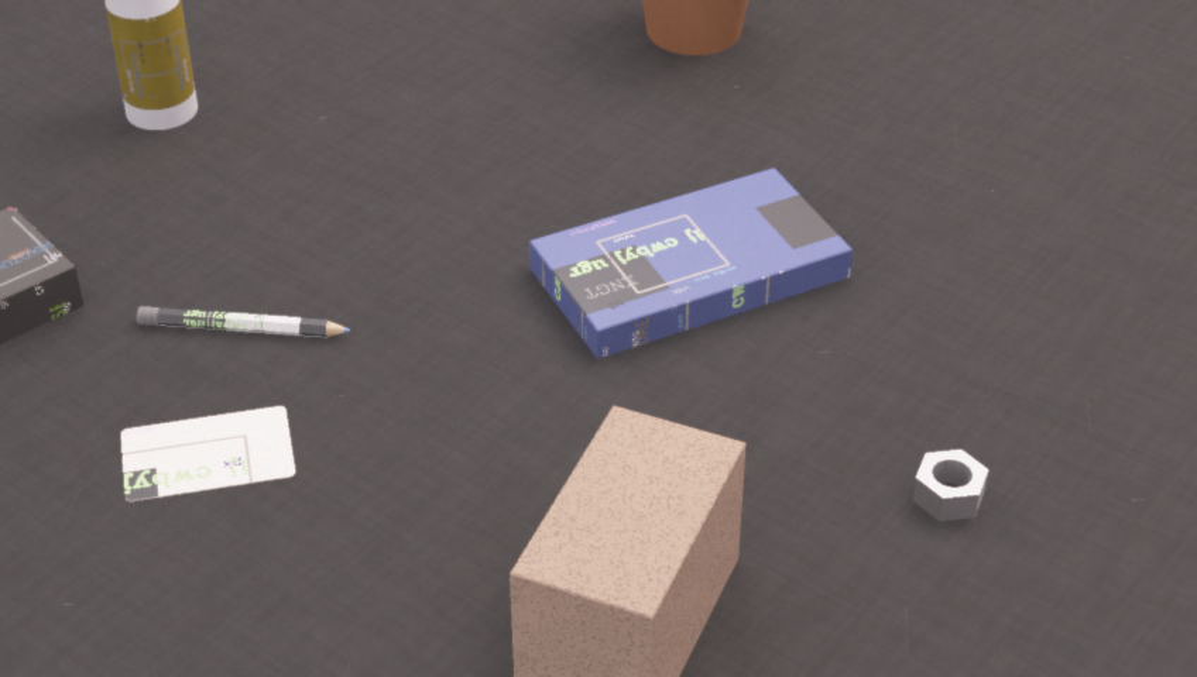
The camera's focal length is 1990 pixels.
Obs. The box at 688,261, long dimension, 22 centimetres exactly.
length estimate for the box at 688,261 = 22 centimetres
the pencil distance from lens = 148 centimetres
